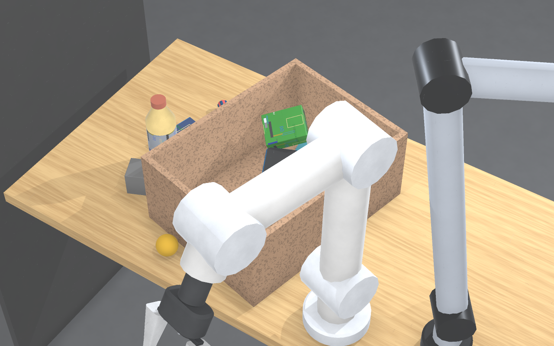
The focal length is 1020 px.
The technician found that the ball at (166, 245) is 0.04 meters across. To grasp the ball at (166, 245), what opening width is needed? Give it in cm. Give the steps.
Real size = 4.0 cm (given)
No estimate is needed, so the answer is 4.0 cm.
